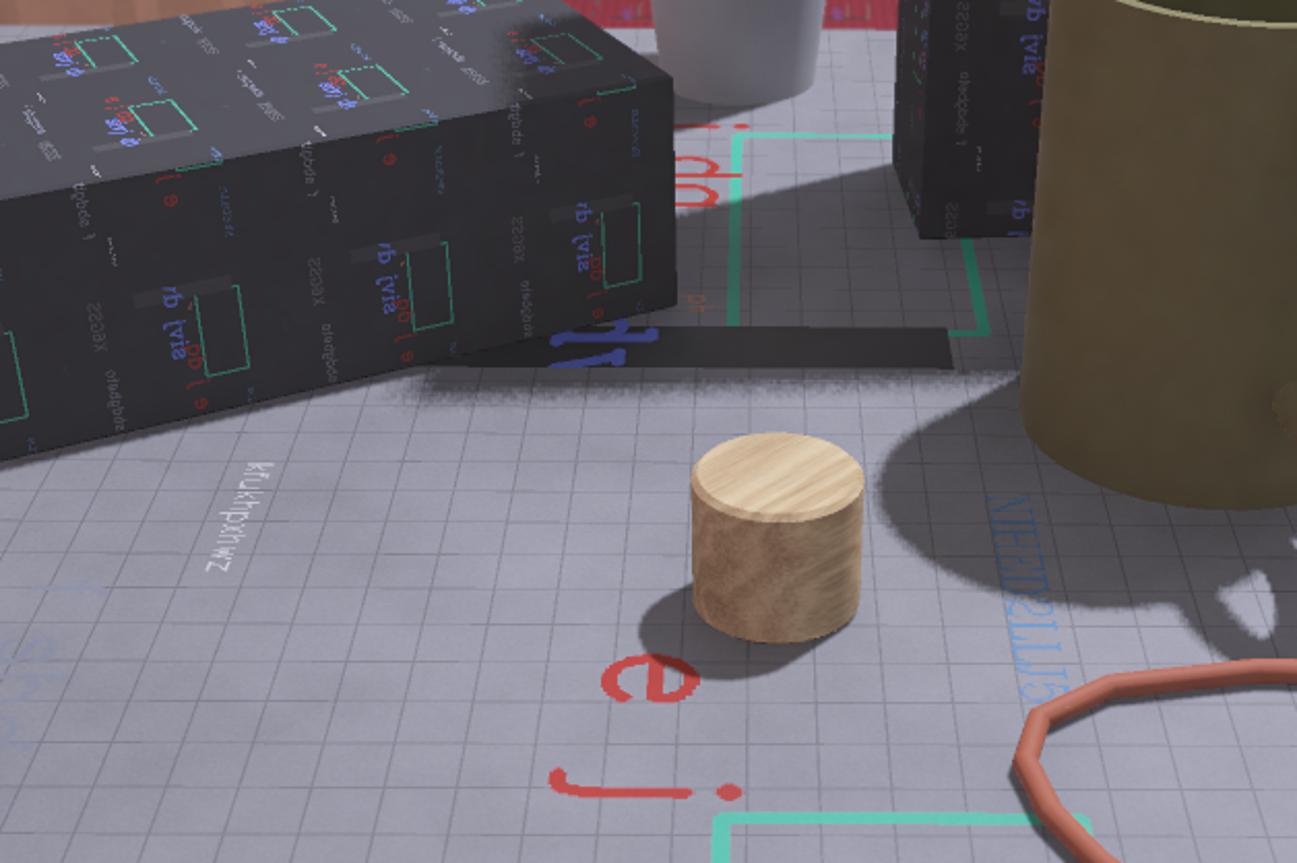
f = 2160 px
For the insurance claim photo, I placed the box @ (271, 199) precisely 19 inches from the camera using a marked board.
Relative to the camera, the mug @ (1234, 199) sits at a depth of 16.9 inches.
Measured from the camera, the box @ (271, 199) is 19 inches away.
